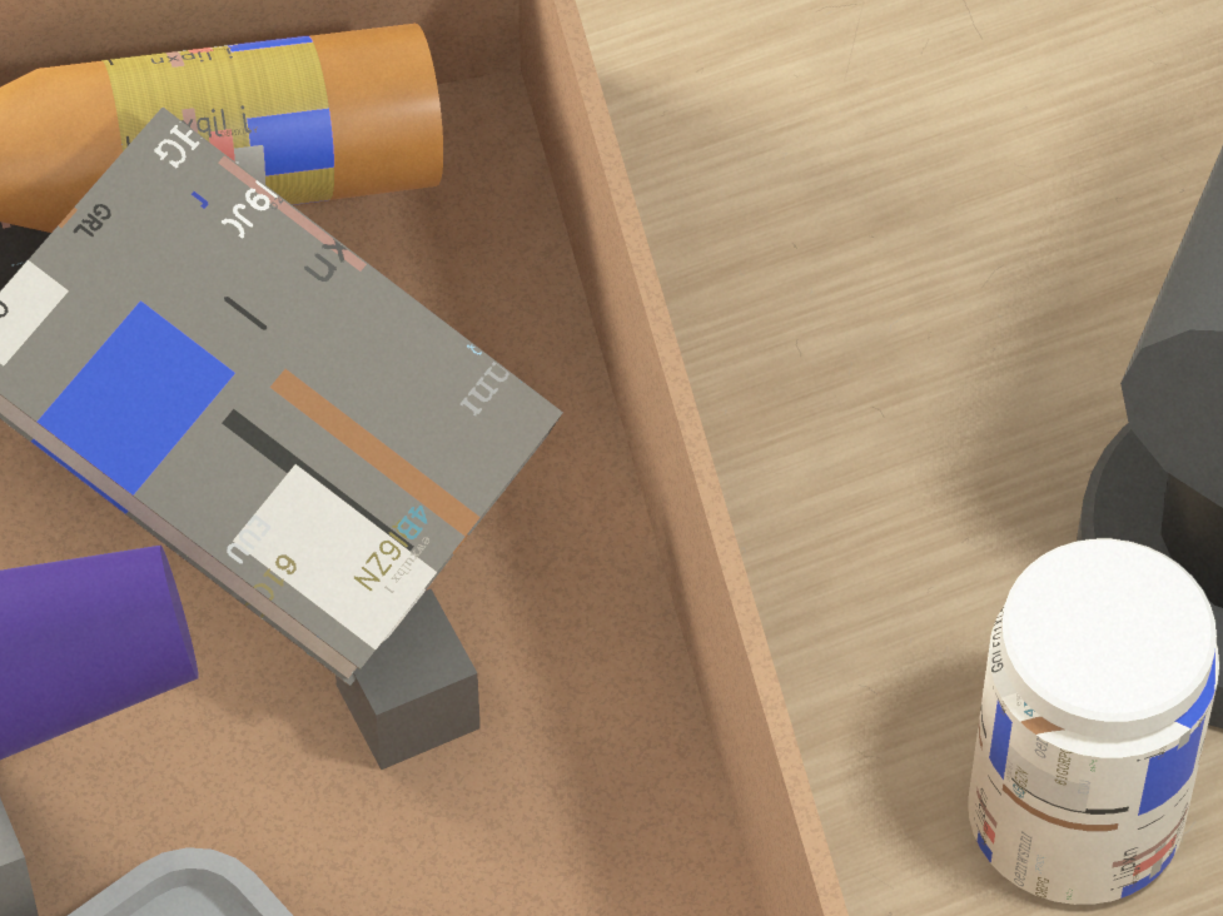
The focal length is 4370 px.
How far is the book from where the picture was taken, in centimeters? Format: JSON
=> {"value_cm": 150}
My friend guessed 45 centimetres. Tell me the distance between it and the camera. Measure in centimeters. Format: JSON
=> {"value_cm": 150}
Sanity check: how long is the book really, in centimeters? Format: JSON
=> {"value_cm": 18}
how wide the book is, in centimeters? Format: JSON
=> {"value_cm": 12}
